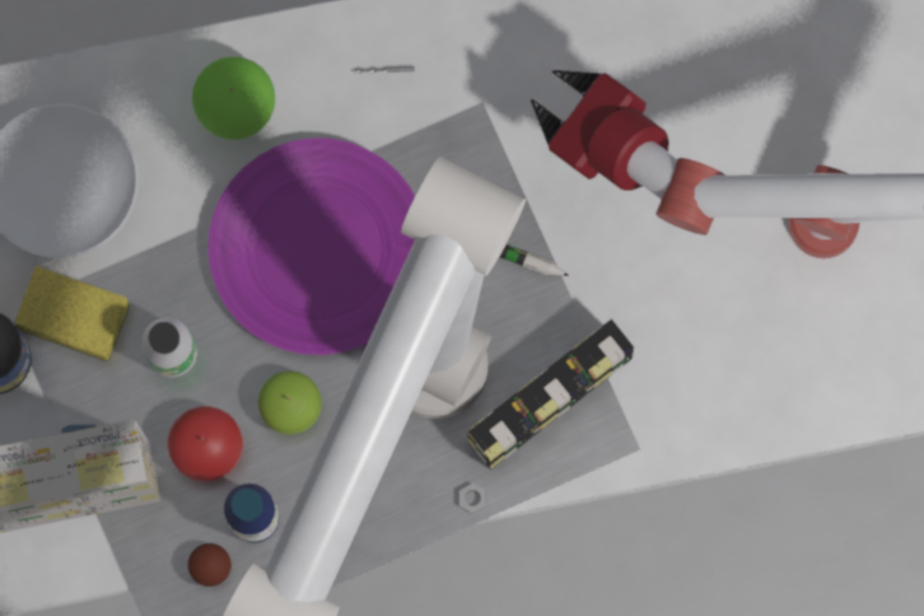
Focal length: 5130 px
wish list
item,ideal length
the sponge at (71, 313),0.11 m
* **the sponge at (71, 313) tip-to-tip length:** 0.1 m
